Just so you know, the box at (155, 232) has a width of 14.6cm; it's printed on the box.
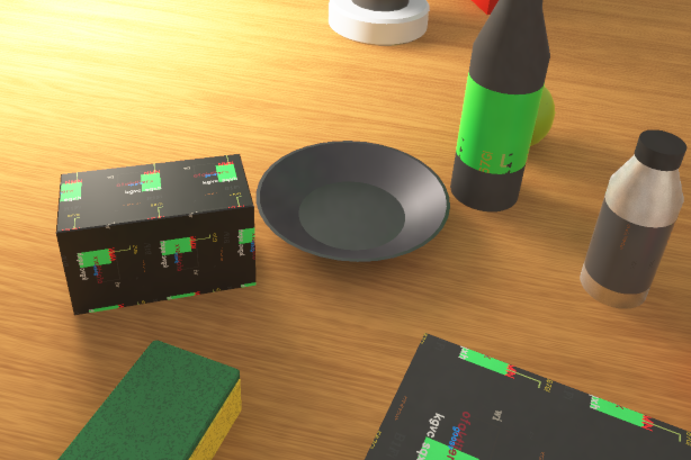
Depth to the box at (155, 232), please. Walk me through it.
Real size = 14.6 cm (your figure)
Edges: (59, 246), (253, 213)
Apparent size = √((253 − 59)² + (246 − 213)²) = 197 px
Focal length ≈ 710 px
Depth = focal length × real size ÷ apparent size = 710 × 14.6 ÷ 197 = 52.6 cm
